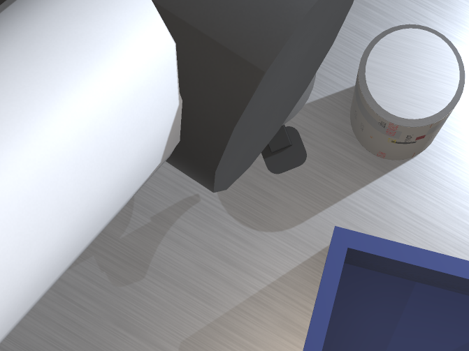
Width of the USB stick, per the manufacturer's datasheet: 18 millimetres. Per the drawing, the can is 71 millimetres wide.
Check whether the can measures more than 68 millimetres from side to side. yes
